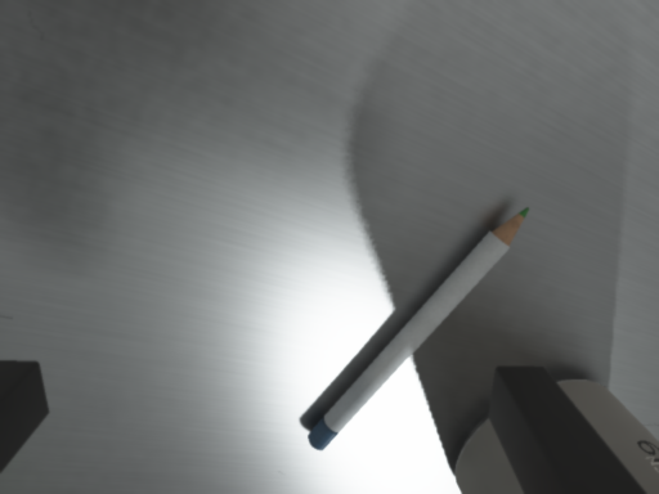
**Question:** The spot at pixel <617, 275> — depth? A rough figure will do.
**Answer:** 7 inches

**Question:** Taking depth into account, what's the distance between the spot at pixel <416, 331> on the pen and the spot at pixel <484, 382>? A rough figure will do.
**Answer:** 2 inches

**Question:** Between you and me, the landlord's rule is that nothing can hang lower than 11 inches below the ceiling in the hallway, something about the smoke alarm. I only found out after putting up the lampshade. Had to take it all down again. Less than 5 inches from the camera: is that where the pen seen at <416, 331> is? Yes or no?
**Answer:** No

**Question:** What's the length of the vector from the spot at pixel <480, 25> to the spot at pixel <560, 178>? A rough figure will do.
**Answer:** 2 inches

